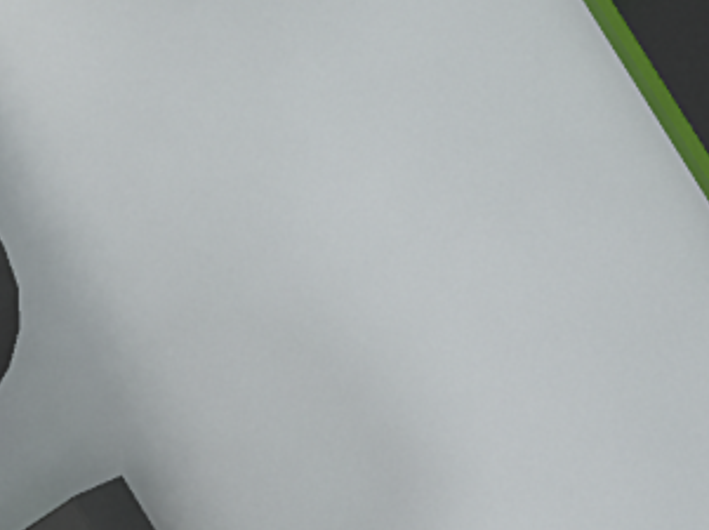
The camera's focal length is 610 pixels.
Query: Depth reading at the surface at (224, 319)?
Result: 0.163 m.
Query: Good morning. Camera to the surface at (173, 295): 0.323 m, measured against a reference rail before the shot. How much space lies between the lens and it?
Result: 0.323 m.
